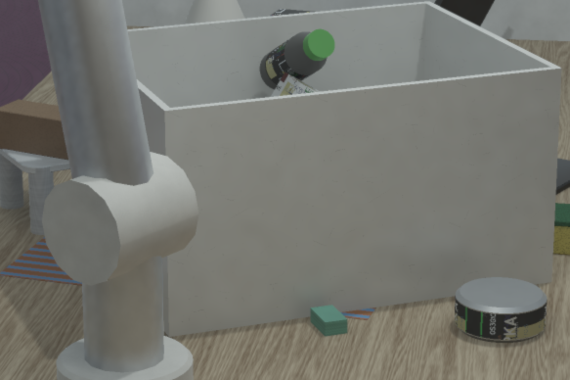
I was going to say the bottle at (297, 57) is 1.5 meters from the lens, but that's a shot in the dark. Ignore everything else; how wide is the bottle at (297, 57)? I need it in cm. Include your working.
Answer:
Distance from the camera ≈ 202.0 cm
Opposite edges: (286, 41), (309, 76)
Size in pixels = √((309 - 286)² + (76 - 41)²) = 42 px
Focal length ≈ 1970 px
Real size = distance from the camera · size in pixels / focal length = 202.0 · 42 / 1970 = 4.3 cm
